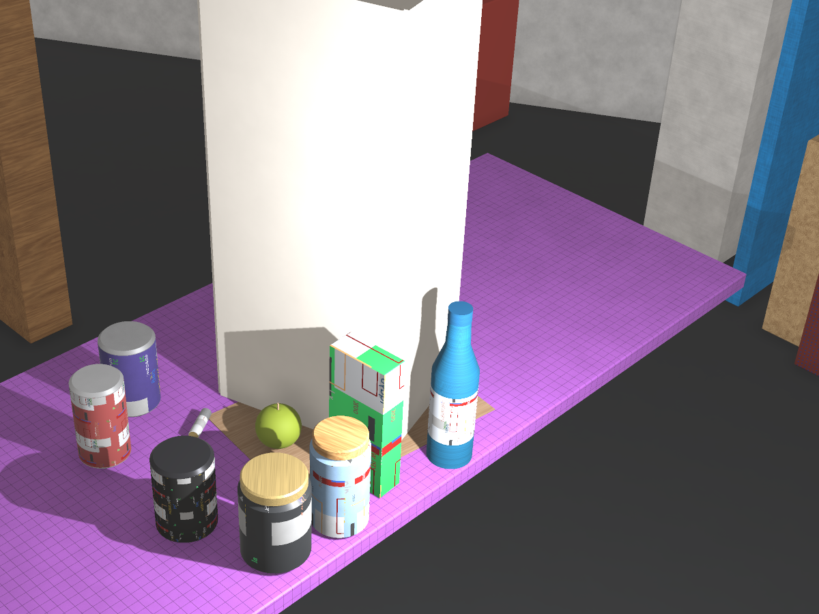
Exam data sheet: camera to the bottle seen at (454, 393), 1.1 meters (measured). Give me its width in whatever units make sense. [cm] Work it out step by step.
Distance = 110.0 cm, as given
Opposite edges: (430, 383), (478, 386)
Span in pixels = √((478 - 430)² + (386 - 383)²) = 48 px
Focal length ≈ 1270 px
Actual span = distance · span in pixels / focal length = 110.0 · 48 / 1270 = 4.2 cm
